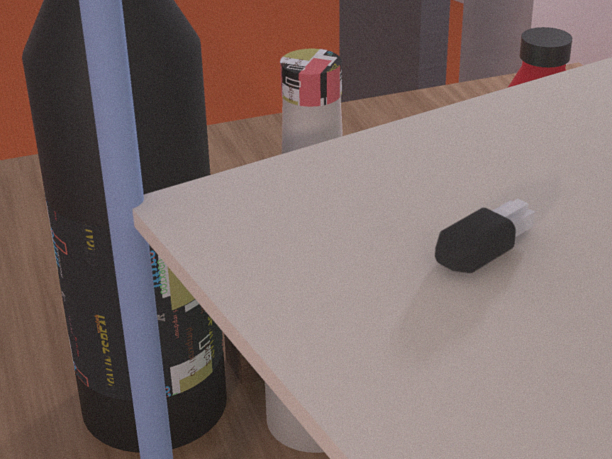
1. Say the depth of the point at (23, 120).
approximately 294.7 centimetres
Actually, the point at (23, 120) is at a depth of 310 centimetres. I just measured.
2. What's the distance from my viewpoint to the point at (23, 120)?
310 centimetres
